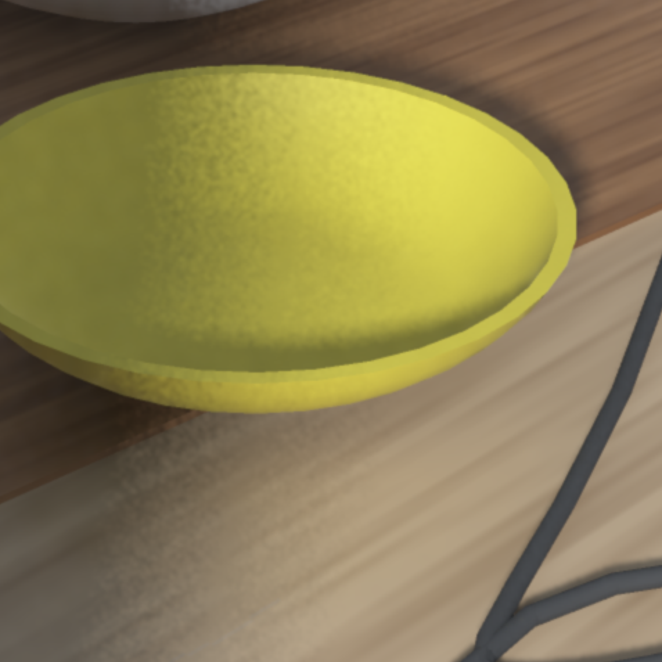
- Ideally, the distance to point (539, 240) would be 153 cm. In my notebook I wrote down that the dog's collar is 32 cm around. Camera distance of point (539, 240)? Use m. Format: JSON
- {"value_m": 0.516}
